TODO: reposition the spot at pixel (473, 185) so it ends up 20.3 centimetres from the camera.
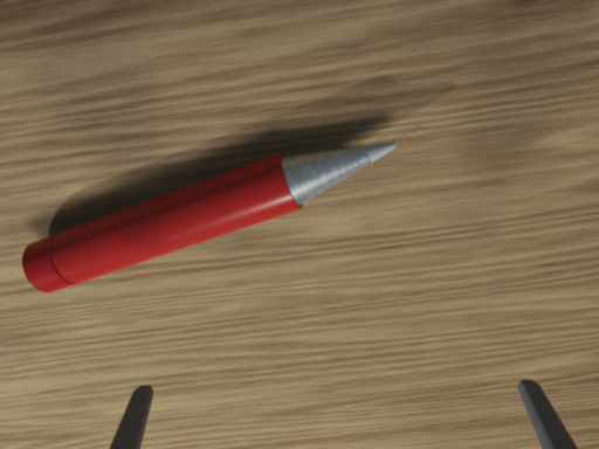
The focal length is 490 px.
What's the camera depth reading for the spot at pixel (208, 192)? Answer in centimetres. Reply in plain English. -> The camera is 14.4 cm from the spot at pixel (208, 192).
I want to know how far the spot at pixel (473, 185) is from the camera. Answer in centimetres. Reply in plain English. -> Looks like 16.1 cm.
